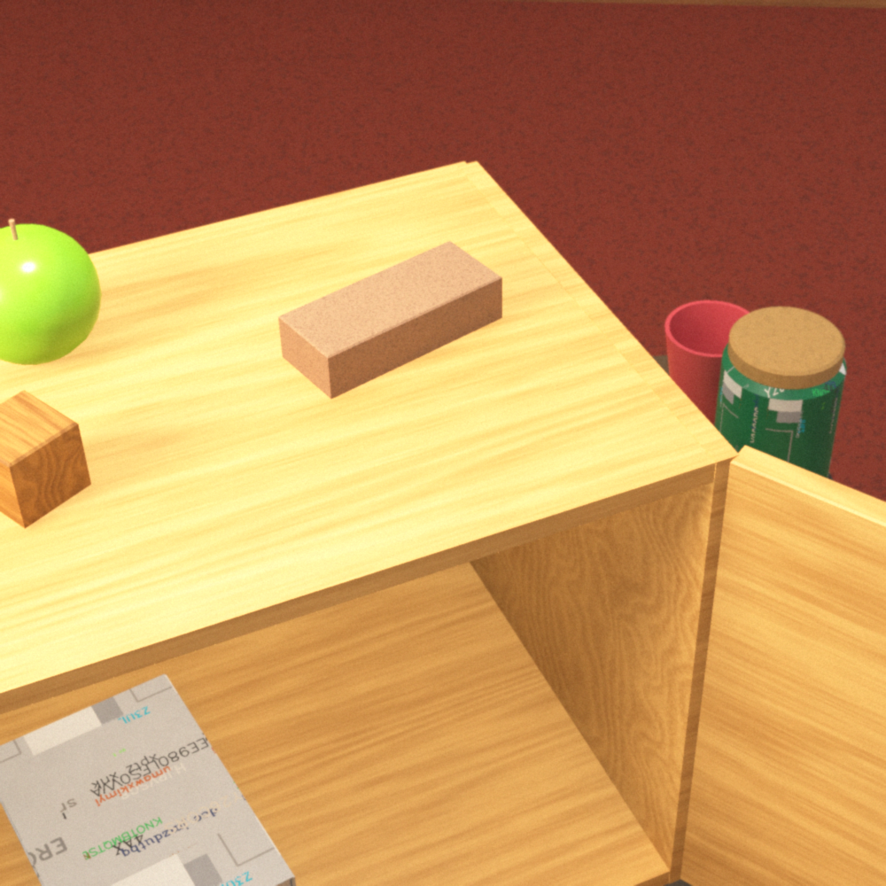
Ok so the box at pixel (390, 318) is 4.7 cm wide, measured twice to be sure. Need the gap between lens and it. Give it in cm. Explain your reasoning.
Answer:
True size = 4.7 cm (as stated)
Endpoints: (373, 275), (411, 361)
Apparent size = √((411 - 373)² + (361 - 275)²) = 94 px
Focal length ≈ 1650 px
Distance = focal length × true size / apparent size = 1650 × 4.7 / 94 = 82.5 cm
